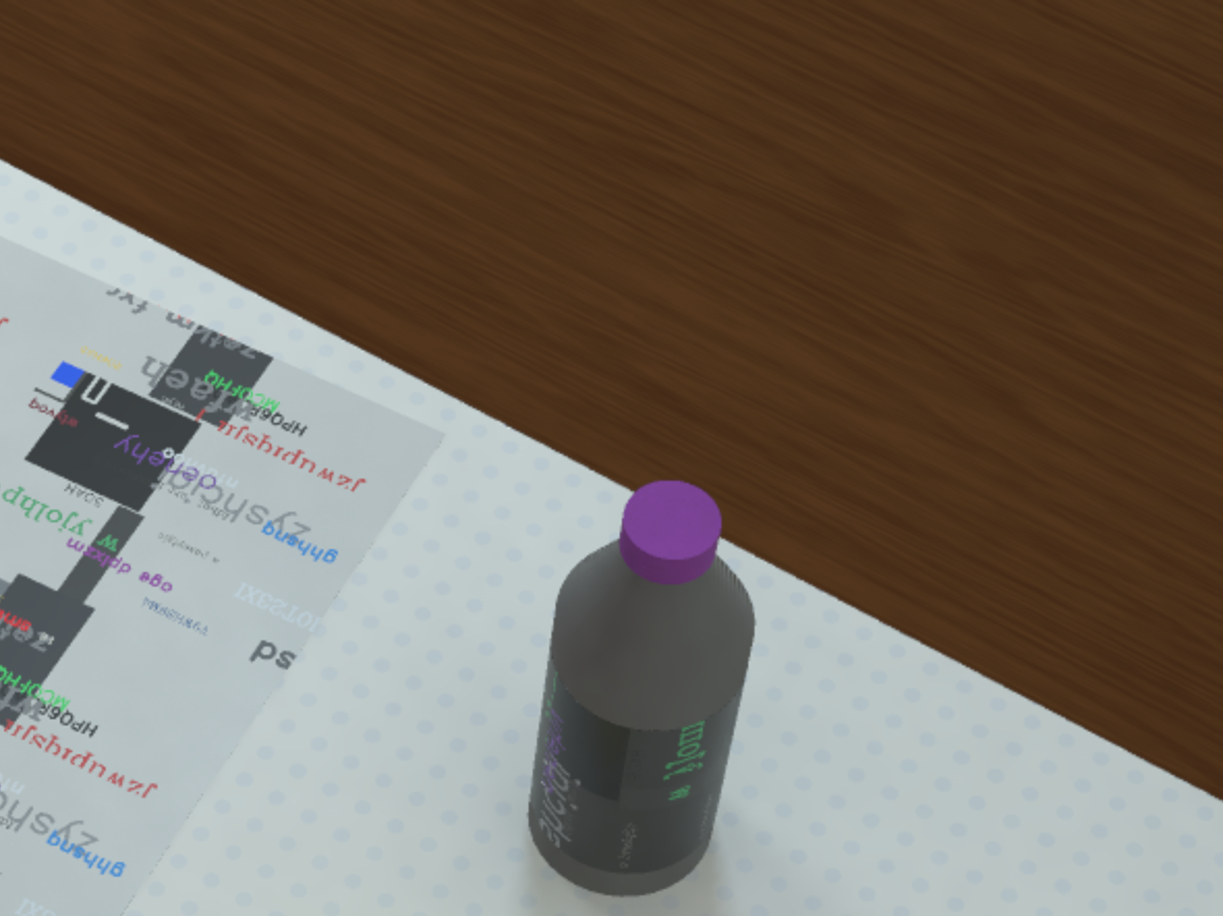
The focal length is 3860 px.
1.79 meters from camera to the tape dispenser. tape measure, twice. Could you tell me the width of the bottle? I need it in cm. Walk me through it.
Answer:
Distance from the camera ~ 122.6 cm
Edge pixels: (545, 674), (738, 701)
Size in the image = sqrt((738 - 545)**2 + (701 - 674)**2) = 195 px
Physical size = distance from the camera * size in the image / focal length = 122.6 * 195 / 3860 = 6.2 cm
